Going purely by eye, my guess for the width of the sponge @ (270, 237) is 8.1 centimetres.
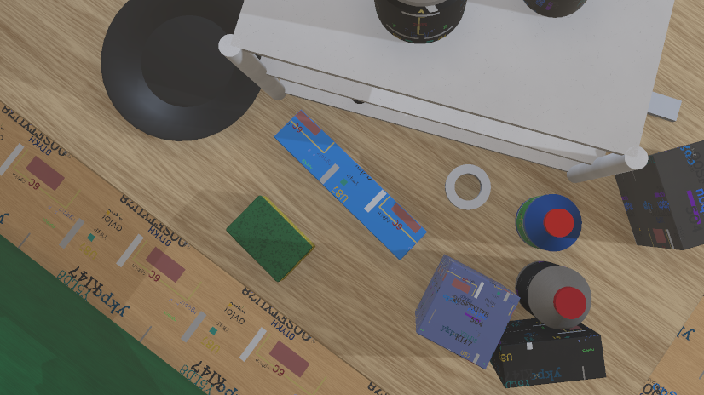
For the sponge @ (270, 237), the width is 5.9 centimetres.
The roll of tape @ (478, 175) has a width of 5.3 centimetres.
